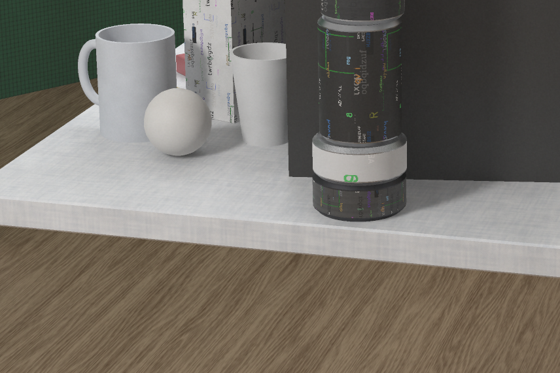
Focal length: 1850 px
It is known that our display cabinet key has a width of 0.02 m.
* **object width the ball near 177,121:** 0.07 m.
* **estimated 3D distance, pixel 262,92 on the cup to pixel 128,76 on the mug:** 0.14 m.
